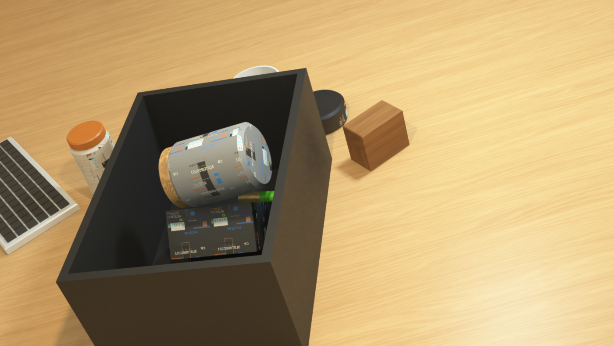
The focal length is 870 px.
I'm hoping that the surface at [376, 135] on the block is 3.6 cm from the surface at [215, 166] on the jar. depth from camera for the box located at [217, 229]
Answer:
I'd say 115.3 cm.
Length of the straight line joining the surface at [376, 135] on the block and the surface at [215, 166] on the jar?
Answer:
It comes to 29 cm.
